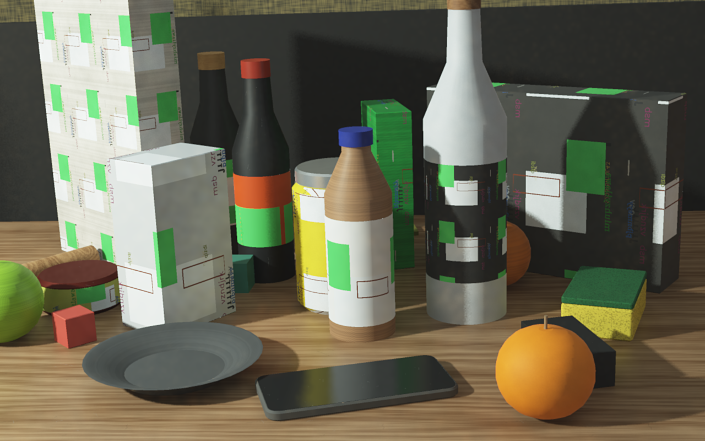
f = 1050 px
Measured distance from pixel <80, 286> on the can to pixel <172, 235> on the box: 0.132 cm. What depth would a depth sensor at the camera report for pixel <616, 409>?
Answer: It's about 0.786 m away.
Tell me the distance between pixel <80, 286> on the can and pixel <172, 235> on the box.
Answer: I think there's been a mix-up: it looks like 0.132 m, not 0.132 cm.
